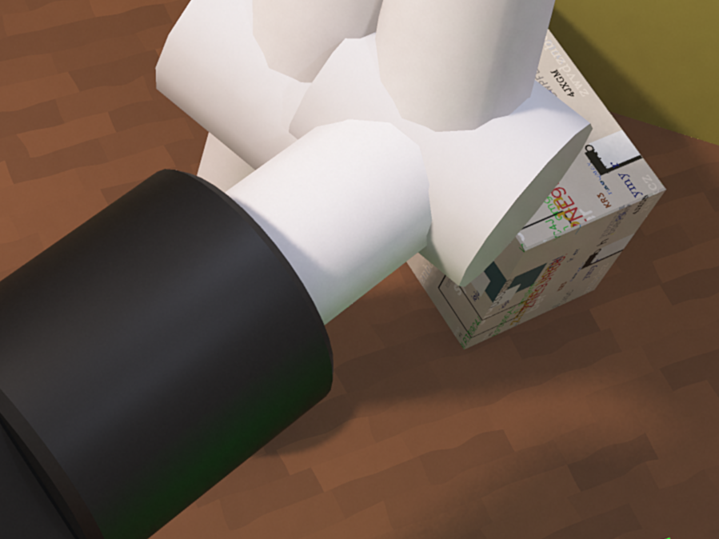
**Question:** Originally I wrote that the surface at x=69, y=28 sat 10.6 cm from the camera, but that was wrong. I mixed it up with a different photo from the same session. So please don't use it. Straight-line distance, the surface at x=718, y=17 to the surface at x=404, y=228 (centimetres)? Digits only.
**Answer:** 30.5

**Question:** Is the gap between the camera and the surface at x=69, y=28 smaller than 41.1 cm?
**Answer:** No

